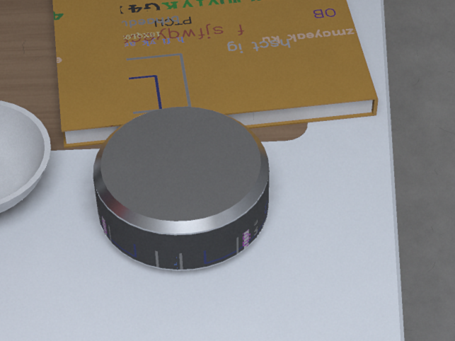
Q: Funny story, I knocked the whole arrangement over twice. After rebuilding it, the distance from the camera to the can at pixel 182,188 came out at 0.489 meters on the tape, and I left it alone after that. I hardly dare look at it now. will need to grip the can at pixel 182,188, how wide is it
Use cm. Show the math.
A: Depth = 48.9 cm, as given
Opposite edges: (95, 188), (268, 188)
Apparent size = 268 - 95 = 173 px
Focal length ~ 1200 px
Physical size = depth * apparent size / focal length = 48.9 * 173 / 1200 = 7.0 cm
